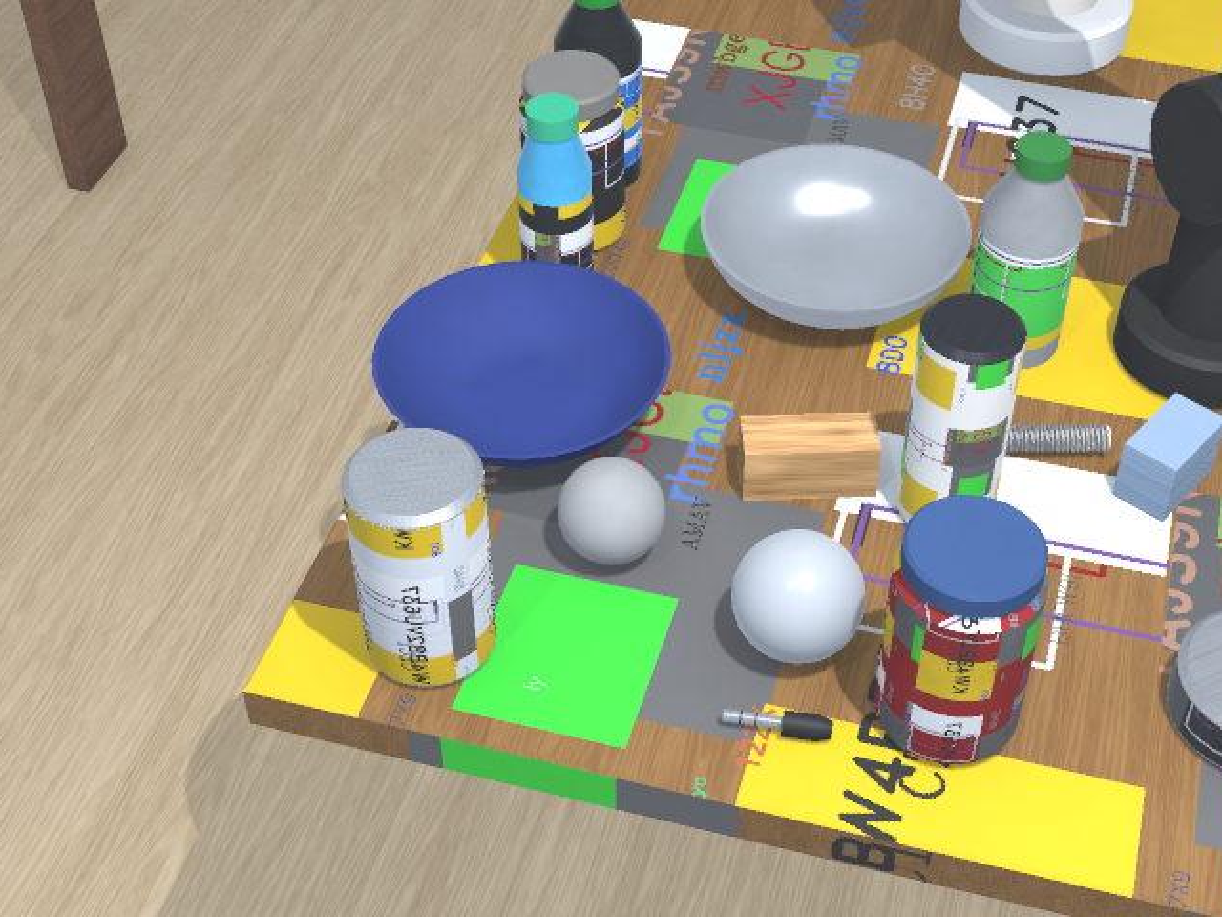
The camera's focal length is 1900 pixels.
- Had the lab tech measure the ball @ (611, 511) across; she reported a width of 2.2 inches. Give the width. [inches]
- 2.2 inches
